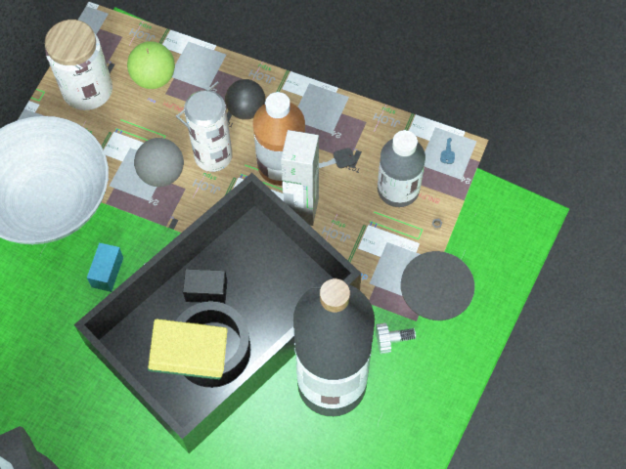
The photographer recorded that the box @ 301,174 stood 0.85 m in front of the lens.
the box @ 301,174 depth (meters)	0.85
